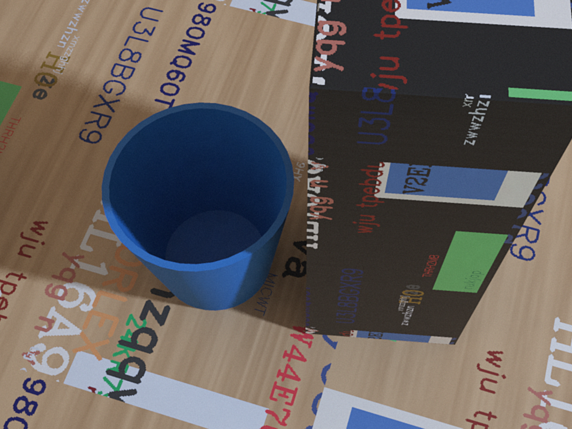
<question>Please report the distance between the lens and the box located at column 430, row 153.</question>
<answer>22.2 centimetres</answer>
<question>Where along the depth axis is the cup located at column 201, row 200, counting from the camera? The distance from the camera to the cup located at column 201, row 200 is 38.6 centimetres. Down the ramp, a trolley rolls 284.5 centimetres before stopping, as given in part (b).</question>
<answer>38.6 centimetres</answer>
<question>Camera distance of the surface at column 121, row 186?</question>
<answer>33.3 centimetres</answer>
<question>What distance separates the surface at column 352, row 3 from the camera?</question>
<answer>20.8 centimetres</answer>
